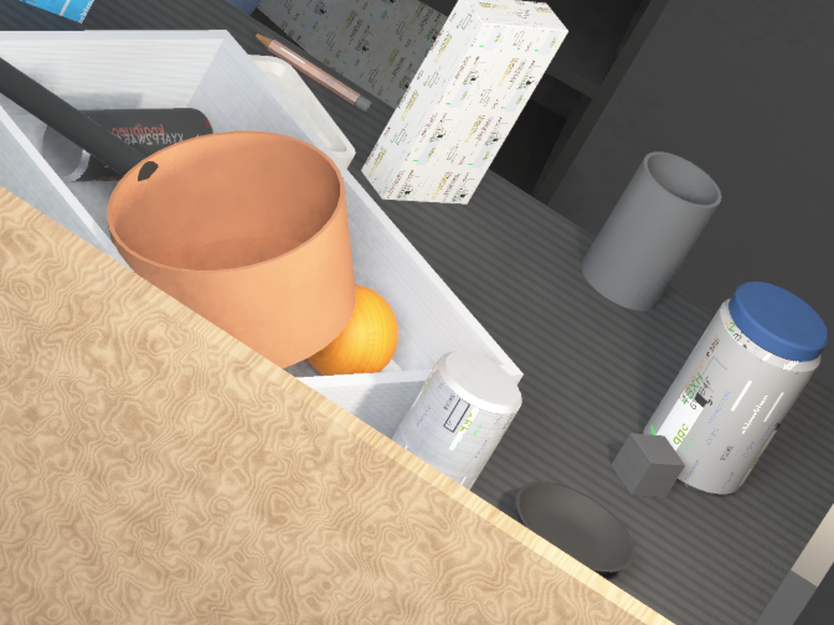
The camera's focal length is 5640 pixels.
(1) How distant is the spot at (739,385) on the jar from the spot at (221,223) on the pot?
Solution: approximately 1.3 feet
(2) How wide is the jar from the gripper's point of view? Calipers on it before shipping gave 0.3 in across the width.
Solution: I think there's been a mix-up: it looks like 0.3 feet, not 0.3 in.
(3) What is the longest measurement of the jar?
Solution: approximately 0.5 feet
